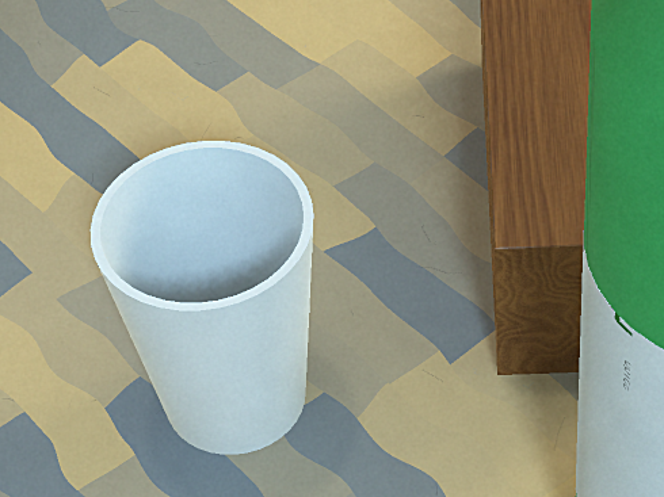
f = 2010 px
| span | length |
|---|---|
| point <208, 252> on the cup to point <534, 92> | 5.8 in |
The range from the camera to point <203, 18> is 38.5 in.
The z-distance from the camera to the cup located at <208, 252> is 31.8 in.
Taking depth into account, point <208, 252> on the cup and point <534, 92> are 5.8 in apart.
